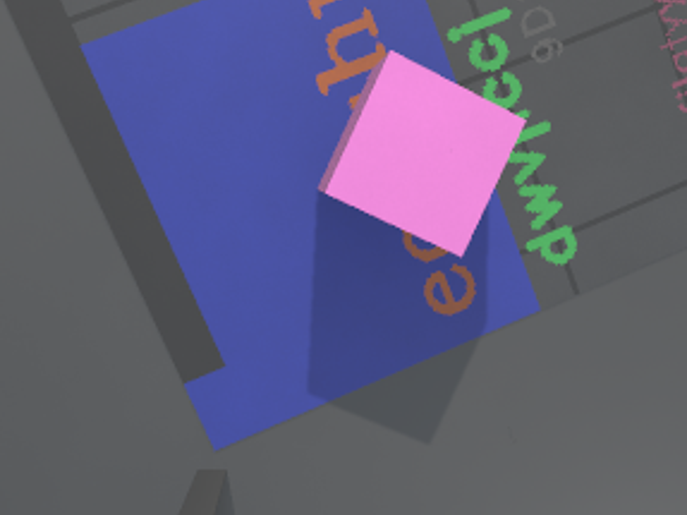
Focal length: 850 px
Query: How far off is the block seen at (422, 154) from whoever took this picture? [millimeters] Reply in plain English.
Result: The scene depth at the block seen at (422, 154) is 186 mm.
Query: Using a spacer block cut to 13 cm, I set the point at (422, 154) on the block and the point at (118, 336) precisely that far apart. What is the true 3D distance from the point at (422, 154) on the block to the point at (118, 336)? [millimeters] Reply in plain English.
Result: The distance from the point at (422, 154) on the block to the point at (118, 336) is 130 mm.
